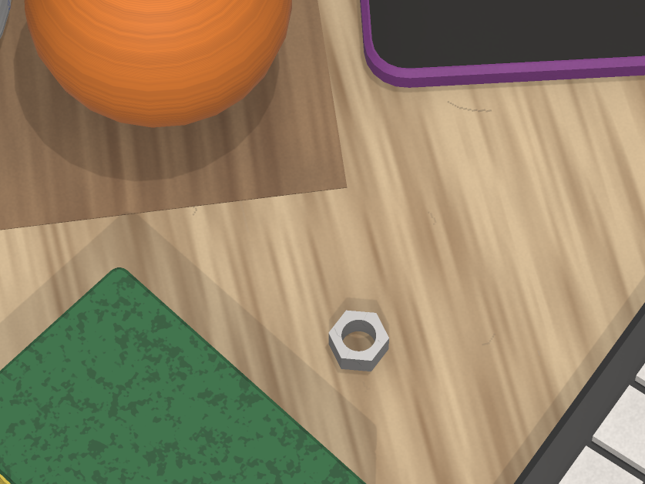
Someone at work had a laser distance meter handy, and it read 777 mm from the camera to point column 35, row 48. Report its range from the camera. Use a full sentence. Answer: In camera coordinates, point column 35, row 48 has a depth of 777 mm.
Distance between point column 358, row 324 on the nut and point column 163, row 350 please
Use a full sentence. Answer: The direct distance between point column 358, row 324 on the nut and point column 163, row 350 works out to 57 mm.
